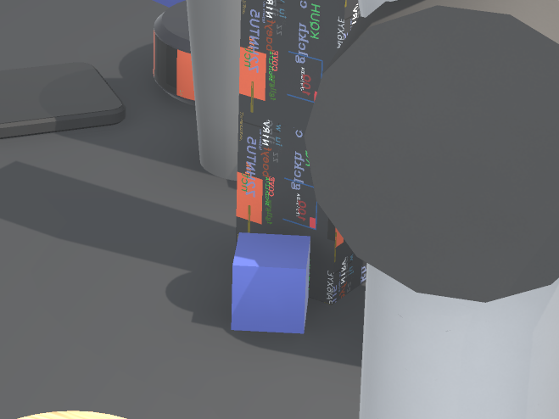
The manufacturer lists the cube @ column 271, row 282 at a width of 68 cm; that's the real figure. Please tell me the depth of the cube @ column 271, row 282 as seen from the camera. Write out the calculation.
68 cm can't be right, so I'll go by the picture.
Physical size ≈ 3.1 cm
Endpoints: (232, 281), (308, 284)
Size in pixels = sqrt((308 - 232)^2 + (284 - 281)^2) = 76 px
Focal length ≈ 2130 px
Distance = focal length * physical size / size in pixels = 2130 * 3.1 / 76 = 86.9 cm
